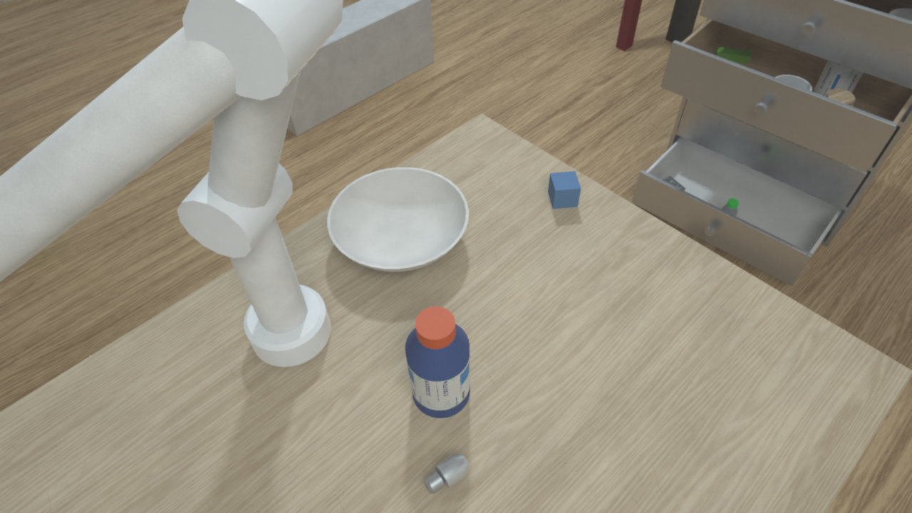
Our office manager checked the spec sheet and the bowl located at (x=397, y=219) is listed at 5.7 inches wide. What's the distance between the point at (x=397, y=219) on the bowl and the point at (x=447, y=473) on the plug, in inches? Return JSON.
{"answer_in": 11.5}

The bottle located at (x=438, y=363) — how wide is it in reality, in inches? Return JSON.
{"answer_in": 1.9}

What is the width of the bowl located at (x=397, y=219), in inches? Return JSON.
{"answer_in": 5.7}

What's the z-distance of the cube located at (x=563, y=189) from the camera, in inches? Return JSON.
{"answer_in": 25.8}

